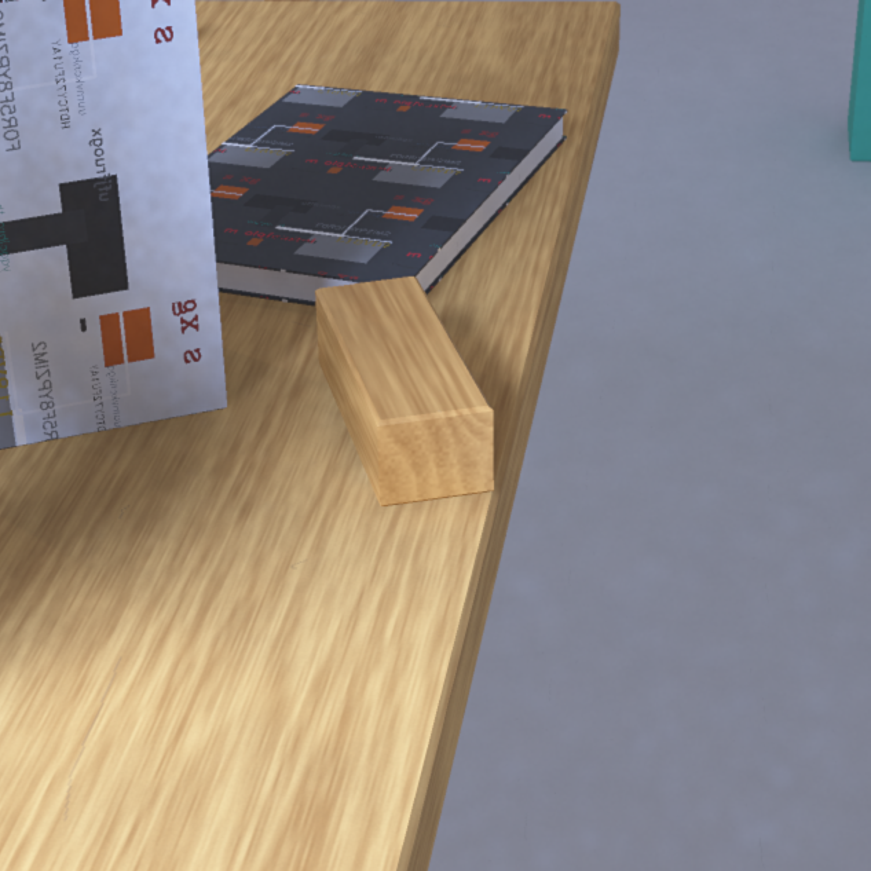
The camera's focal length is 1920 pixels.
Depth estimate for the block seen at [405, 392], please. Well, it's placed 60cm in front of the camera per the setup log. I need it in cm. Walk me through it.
Distance = 60.0 cm (given)
So the depth is 60.0 cm.
